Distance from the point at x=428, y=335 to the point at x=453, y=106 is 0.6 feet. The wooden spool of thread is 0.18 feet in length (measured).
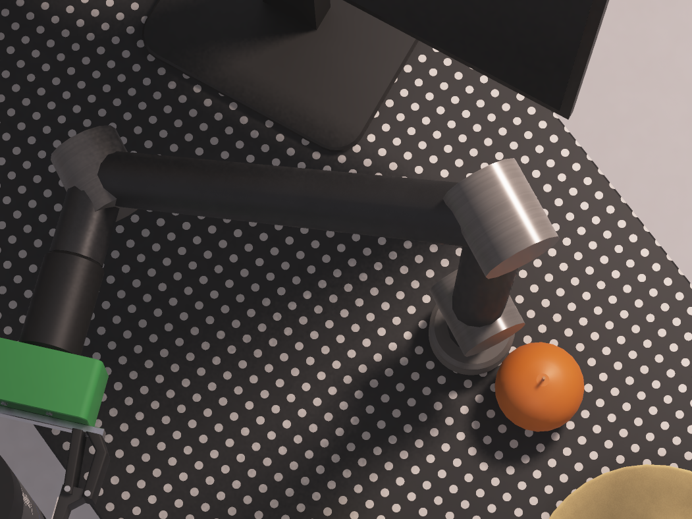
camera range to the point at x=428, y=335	4.7 feet
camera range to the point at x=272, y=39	4.9 feet
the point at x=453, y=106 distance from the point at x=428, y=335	0.6 feet
